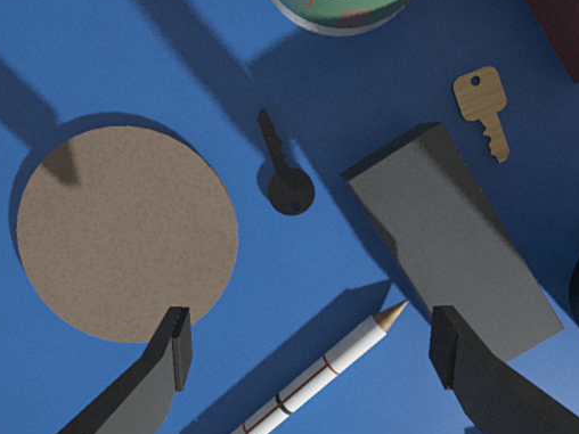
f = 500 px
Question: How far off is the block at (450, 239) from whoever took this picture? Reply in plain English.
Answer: The block at (450, 239) sits about 7.1 inches away.

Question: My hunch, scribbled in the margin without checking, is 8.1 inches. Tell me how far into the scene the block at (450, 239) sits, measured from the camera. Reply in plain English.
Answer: Approximately 7.1 inches.

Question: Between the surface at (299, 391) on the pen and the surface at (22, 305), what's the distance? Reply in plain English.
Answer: Around 4.9 inches, point to point.

